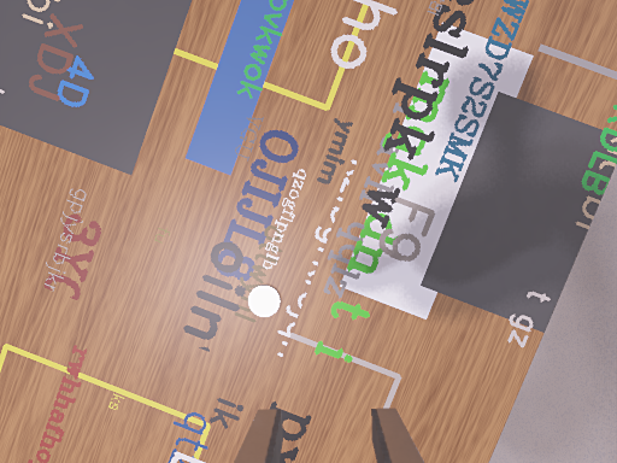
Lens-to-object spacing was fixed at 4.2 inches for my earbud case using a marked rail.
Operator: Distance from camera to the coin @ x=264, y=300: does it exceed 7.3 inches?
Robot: Yes.
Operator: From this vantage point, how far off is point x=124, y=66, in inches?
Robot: The camera is 10 inches from point x=124, y=66.
